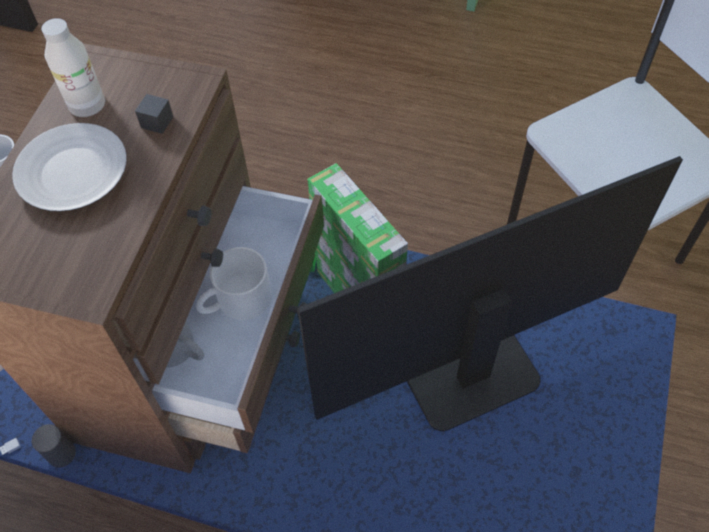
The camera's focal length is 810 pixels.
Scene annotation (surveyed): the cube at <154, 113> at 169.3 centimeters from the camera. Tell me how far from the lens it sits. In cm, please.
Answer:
169.3 centimeters
